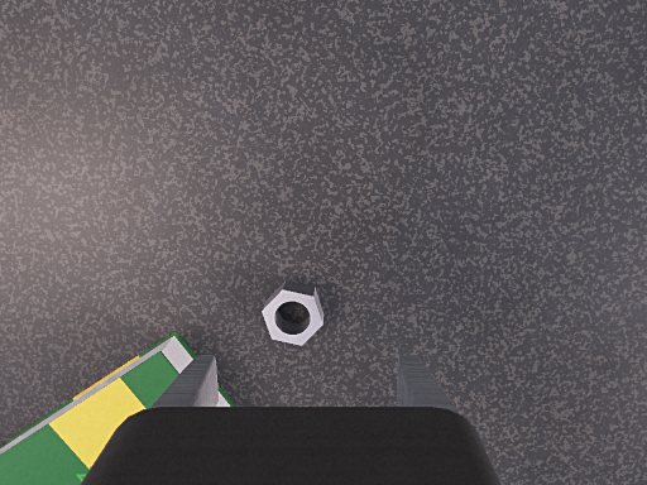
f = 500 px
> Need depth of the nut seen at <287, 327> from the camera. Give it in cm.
24.3 cm
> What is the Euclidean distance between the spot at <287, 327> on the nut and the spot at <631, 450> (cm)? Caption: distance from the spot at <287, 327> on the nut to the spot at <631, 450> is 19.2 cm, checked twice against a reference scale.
19.2 cm
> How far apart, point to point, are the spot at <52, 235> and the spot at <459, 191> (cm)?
19.6 cm
